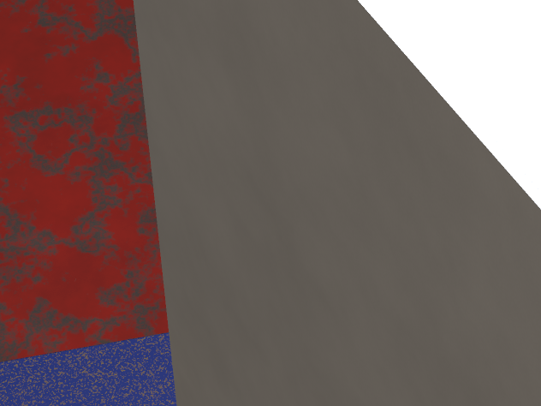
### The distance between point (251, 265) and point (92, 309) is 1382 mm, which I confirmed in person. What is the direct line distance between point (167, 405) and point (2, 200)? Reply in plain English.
I get 1089 mm.

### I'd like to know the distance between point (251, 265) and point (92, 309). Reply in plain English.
1382 mm

